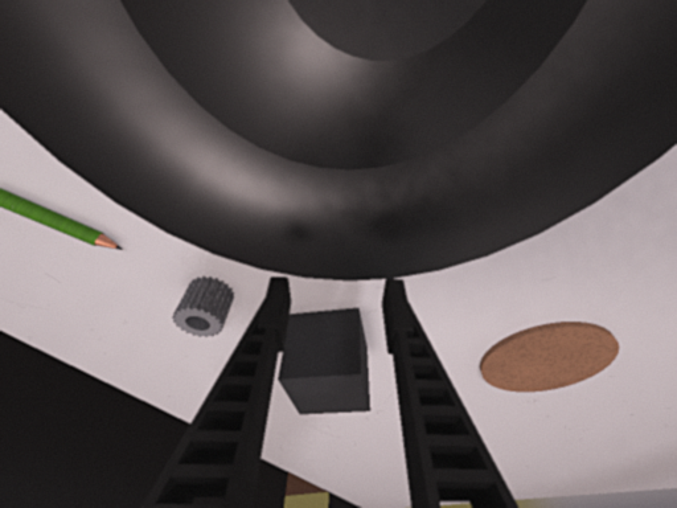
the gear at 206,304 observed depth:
16.4 centimetres.
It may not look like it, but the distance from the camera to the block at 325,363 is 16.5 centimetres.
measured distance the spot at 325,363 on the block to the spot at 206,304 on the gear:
7.1 centimetres.
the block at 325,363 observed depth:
16.5 centimetres.
